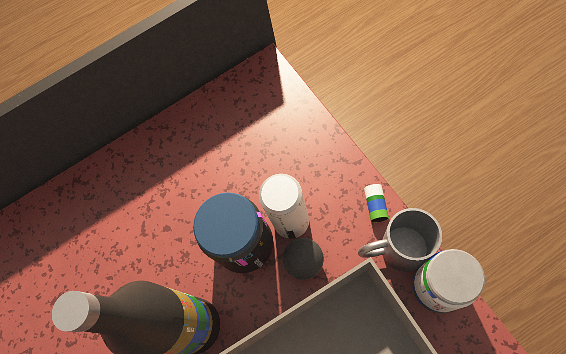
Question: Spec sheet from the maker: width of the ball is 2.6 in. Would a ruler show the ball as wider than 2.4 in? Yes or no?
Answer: Yes.

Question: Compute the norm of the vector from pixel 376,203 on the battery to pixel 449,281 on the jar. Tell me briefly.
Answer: I get 7.6 in.

